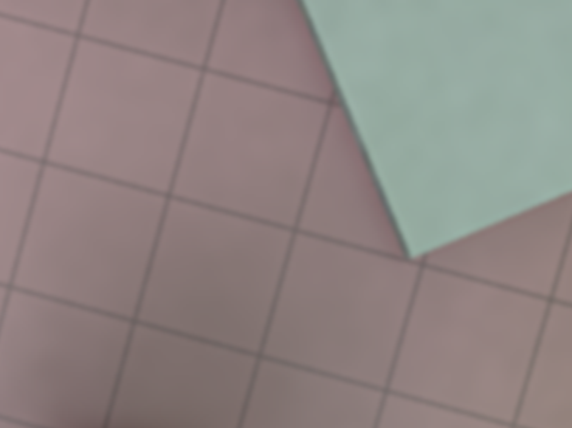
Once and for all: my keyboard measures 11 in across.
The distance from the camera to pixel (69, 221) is 4 in.
